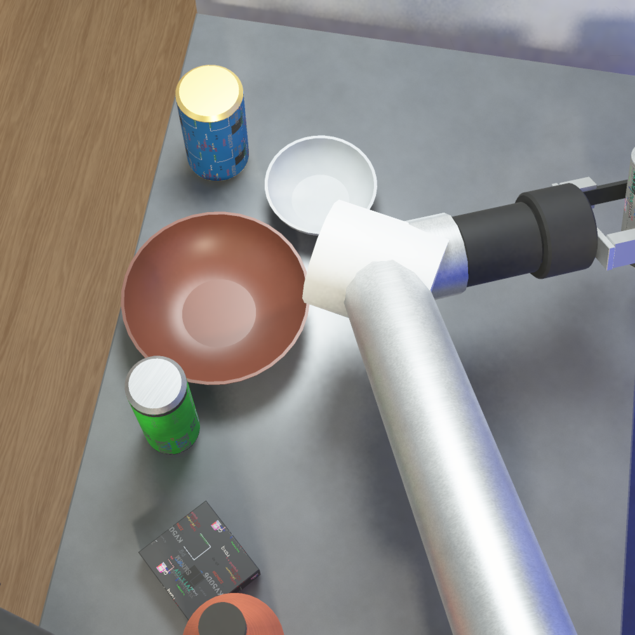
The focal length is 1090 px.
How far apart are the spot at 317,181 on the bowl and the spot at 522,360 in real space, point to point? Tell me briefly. 285 millimeters or so.
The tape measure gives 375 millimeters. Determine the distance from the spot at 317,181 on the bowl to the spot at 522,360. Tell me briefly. 375 millimeters, going by the figure you gave.
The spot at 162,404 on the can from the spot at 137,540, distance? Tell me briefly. 216 millimeters
